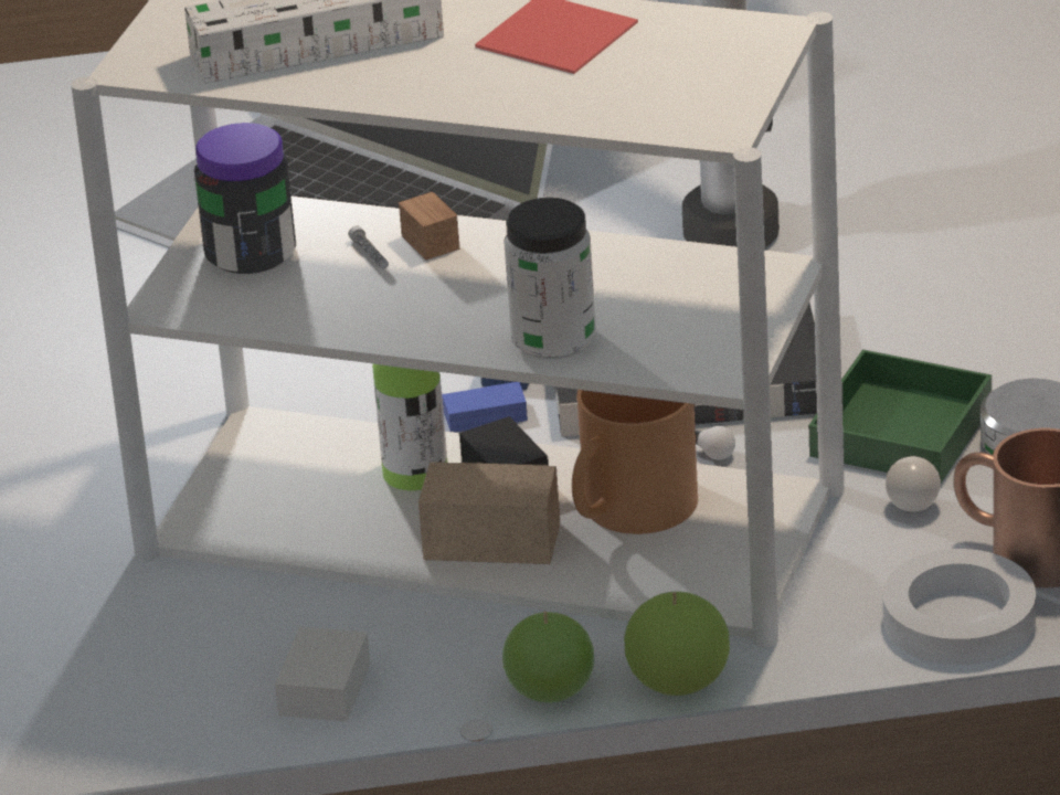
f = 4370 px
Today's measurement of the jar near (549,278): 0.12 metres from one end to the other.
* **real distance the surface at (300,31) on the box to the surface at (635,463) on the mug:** 0.44 metres
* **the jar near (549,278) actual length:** 0.12 metres
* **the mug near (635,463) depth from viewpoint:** 3.38 metres
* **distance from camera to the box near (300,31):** 3.21 metres
